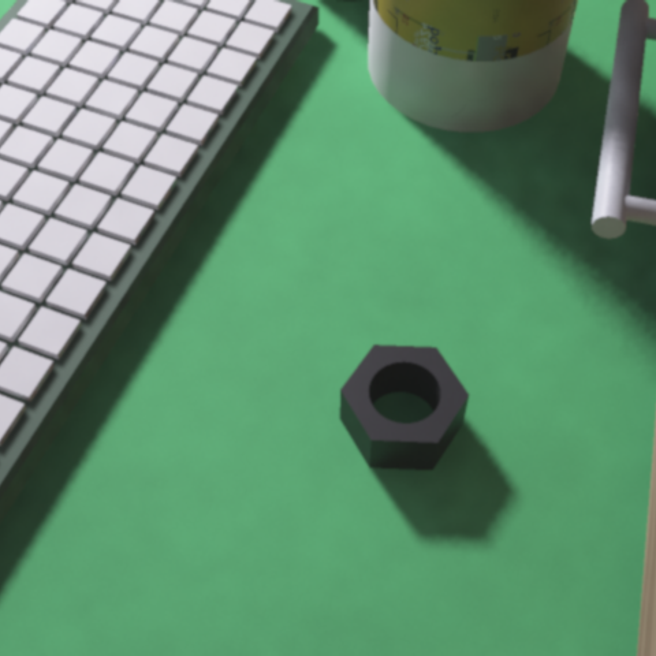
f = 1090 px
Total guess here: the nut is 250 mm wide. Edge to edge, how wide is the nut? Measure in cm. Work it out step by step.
Depth: about 37.5 cm
Endpoints: (340, 405), (465, 409)
Span in pixels = sqrt((465 - 340)^2 + (409 - 405)^2) = 125 px
Physical span = depth * span in pixels / focal length = 37.5 * 125 / 1090 = 4.3 cm
